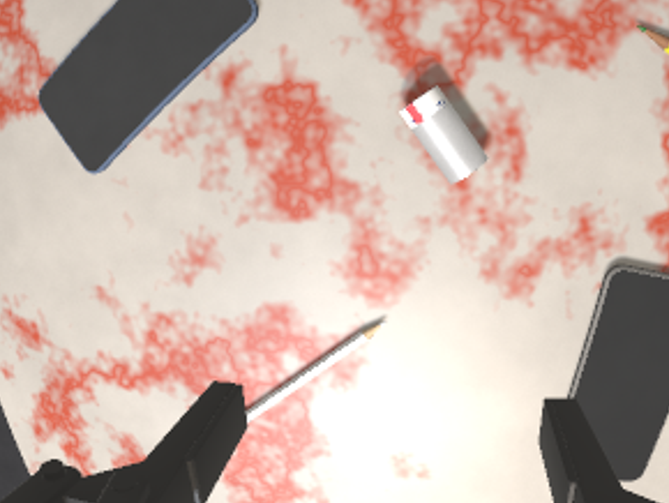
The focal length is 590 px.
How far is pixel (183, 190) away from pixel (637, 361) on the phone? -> ~312 millimetres
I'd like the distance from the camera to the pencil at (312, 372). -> ~376 millimetres
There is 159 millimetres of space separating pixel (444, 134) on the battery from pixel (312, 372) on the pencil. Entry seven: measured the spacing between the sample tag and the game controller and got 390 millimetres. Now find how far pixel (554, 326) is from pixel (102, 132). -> ~288 millimetres
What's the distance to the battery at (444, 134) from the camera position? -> ~279 millimetres
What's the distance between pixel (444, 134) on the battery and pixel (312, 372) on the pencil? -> 159 millimetres
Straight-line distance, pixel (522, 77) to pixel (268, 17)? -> ~140 millimetres
